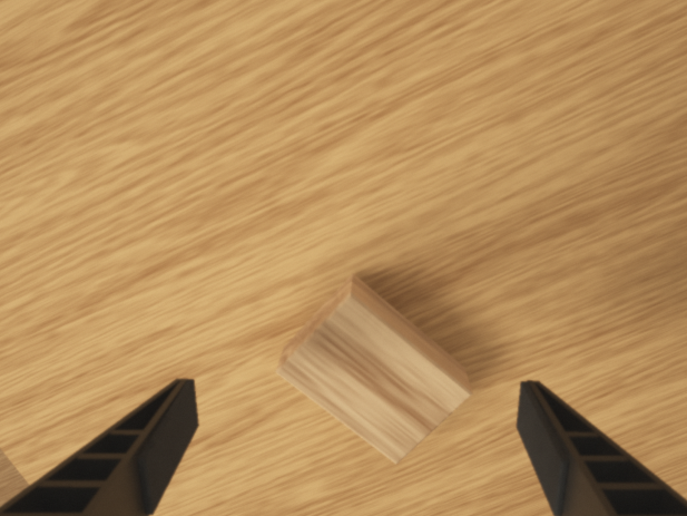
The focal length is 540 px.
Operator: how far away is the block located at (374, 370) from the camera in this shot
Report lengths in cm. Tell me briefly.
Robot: In camera coordinates, the block located at (374, 370) has a depth of 19 centimetres.
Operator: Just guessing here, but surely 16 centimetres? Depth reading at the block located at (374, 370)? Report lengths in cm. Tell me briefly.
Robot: Measured from the camera, the block located at (374, 370) is 19 centimetres away.
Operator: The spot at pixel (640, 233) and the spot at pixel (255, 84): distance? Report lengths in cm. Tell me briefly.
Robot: Between the spot at pixel (640, 233) and the spot at pixel (255, 84), the distance is 14 centimetres.
